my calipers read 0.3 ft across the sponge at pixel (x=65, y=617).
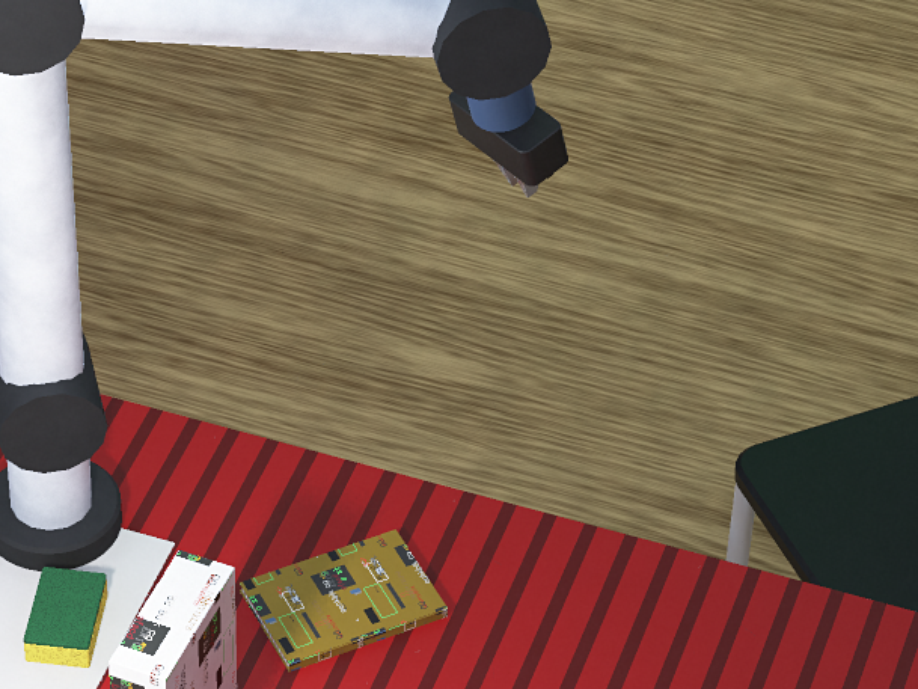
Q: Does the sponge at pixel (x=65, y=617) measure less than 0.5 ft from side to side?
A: yes
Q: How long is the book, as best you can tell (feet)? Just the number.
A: 0.8
